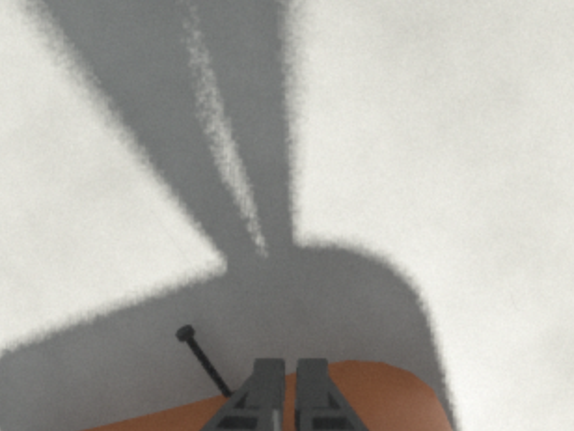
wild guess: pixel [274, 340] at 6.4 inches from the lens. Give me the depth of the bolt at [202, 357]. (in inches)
Maybe 5.3 inches.
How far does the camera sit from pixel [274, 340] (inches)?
Depth: 5.4 inches.
